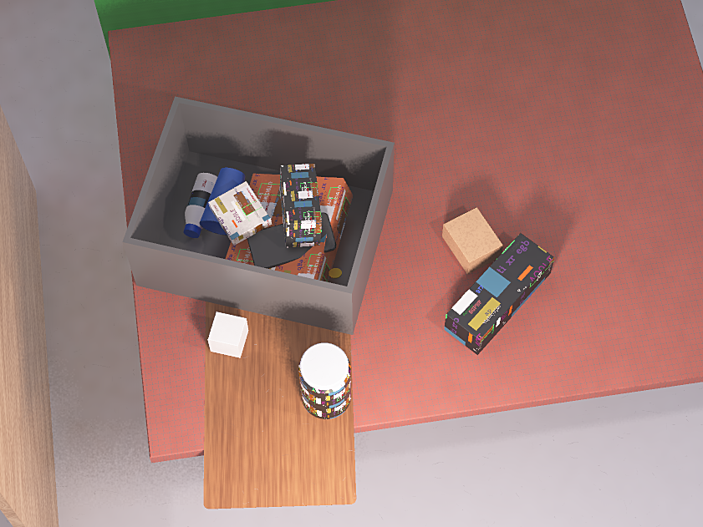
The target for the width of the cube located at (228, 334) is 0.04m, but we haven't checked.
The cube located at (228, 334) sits 2.53m from the camera.
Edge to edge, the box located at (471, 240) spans 0.08m.
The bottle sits 2.65m from the camera.
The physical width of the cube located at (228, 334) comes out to 0.06m.
